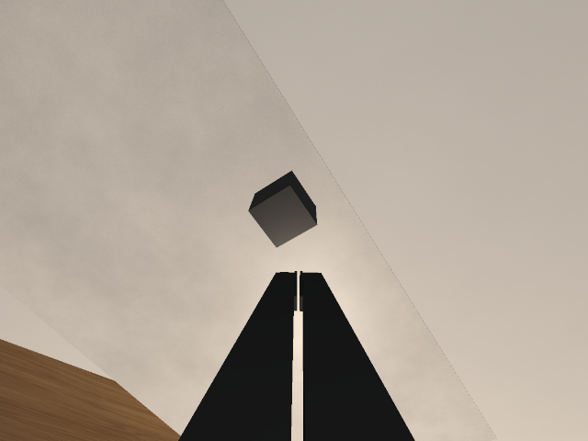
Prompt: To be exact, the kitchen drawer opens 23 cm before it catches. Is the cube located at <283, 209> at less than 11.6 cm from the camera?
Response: No.

